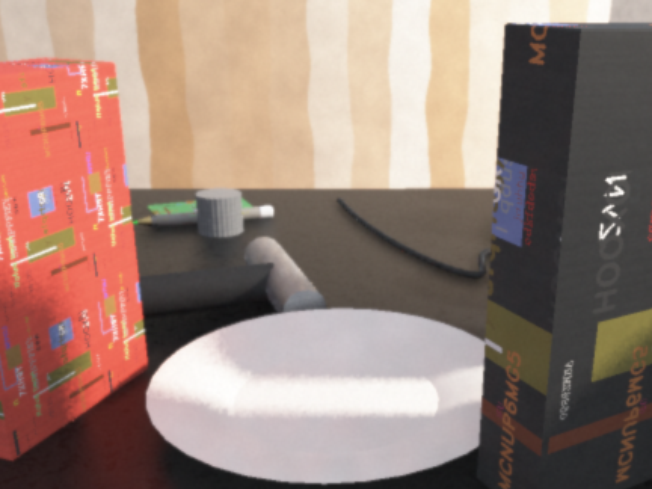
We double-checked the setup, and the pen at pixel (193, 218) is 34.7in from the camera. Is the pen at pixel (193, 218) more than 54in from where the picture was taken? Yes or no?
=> no
